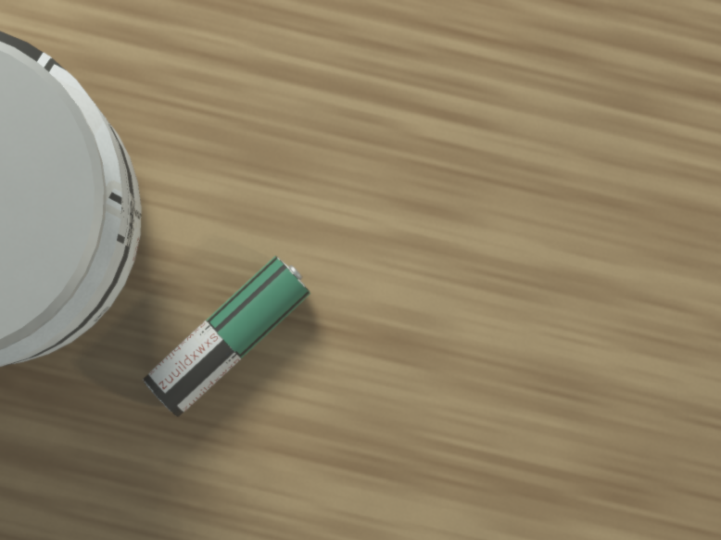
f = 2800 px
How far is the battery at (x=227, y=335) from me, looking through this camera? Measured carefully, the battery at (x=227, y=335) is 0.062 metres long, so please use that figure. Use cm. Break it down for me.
Physical size = 6.2 cm (from the question)
Edges: (159, 398), (297, 270)
Apparent size = sqrt((297 - 159)**2 + (398 - 270)**2) = 188 px
Depth = focal length * physical size / apparent size = 2800 * 6.2 / 188 = 92.3 cm
